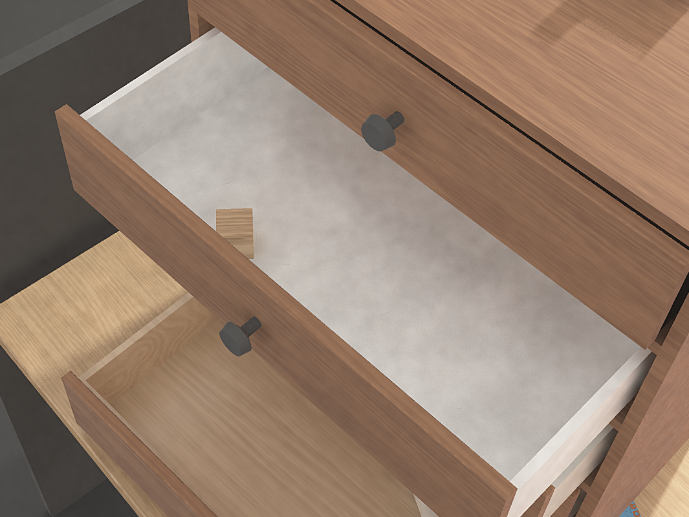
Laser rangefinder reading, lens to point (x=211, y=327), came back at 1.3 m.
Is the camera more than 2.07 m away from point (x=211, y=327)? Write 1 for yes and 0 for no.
0

